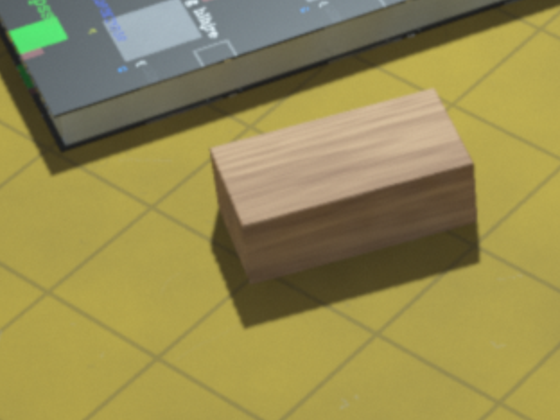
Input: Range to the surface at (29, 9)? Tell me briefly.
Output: Its depth is about 773 millimetres.
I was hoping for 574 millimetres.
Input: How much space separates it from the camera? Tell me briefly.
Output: I'd estimate 773 millimetres.
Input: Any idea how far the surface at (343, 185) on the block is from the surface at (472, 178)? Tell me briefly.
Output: Estimated: 33 millimetres.
